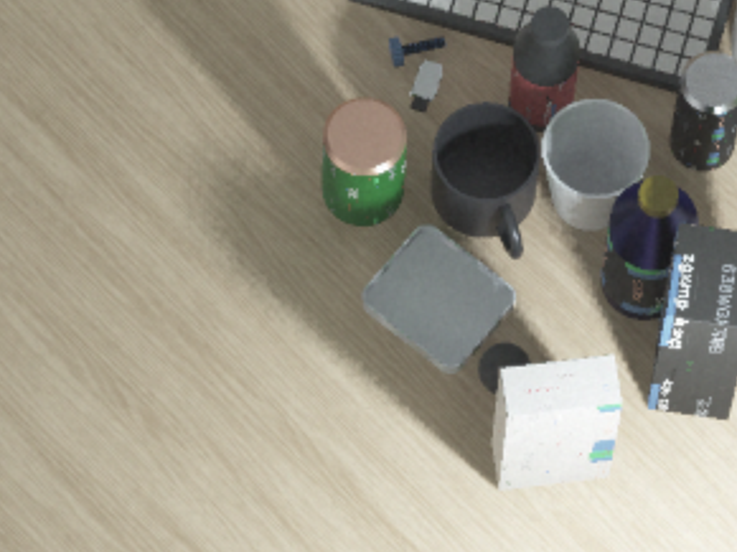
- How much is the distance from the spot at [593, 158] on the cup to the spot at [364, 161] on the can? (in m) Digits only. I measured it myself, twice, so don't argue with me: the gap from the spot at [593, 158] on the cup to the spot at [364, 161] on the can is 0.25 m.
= 0.25
